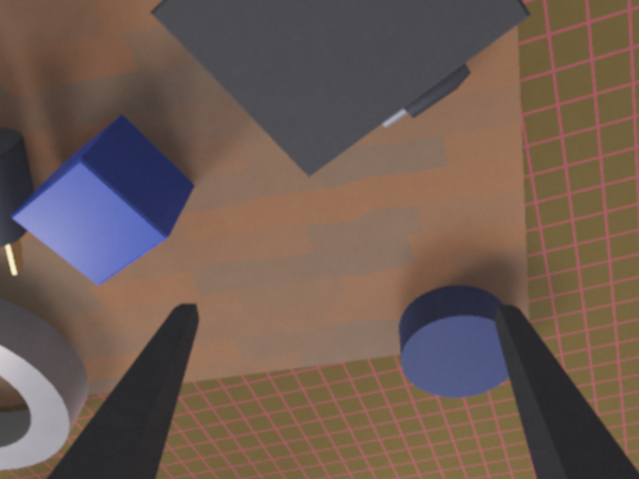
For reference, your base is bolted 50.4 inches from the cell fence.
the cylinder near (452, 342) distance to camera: 9.9 inches.
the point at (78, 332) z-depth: 11.5 inches.
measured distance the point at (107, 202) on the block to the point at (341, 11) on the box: 4.6 inches.
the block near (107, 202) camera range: 7.7 inches.
